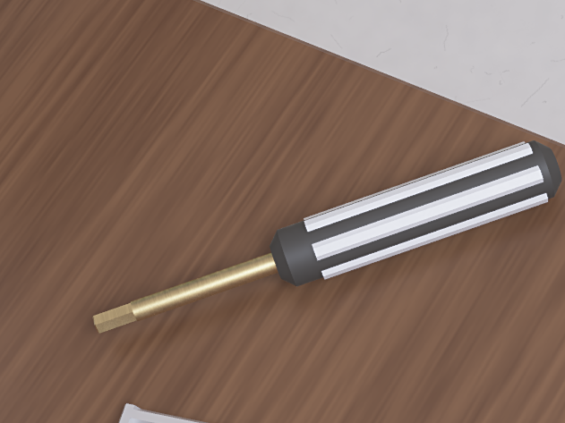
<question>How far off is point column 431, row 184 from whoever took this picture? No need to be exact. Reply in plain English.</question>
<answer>I'd estimate 37 centimeters.</answer>
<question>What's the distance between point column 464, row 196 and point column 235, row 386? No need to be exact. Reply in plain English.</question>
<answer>I get 7 centimeters.</answer>
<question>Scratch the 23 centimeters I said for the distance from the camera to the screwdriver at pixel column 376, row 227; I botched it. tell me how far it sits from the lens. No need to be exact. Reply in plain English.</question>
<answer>Approximately 37 centimeters.</answer>
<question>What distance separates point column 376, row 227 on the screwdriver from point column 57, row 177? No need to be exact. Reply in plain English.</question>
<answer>Close to 9 centimeters.</answer>
